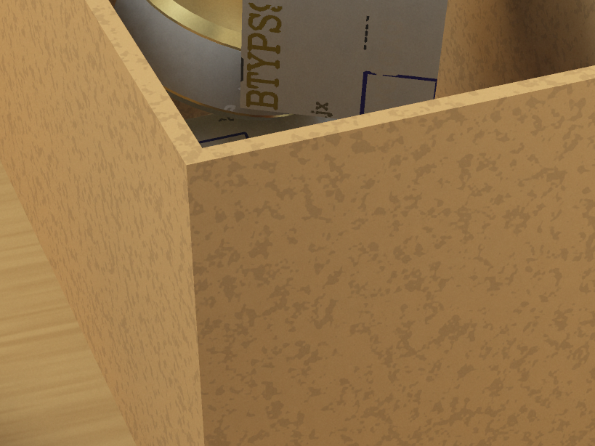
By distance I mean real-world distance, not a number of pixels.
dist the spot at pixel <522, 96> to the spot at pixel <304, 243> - 77 mm
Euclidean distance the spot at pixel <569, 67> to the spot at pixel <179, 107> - 201 mm
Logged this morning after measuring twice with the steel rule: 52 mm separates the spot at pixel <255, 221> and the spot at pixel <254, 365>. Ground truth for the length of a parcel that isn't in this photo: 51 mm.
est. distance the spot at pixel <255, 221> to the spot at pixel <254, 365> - 52 mm
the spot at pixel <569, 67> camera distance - 807 mm
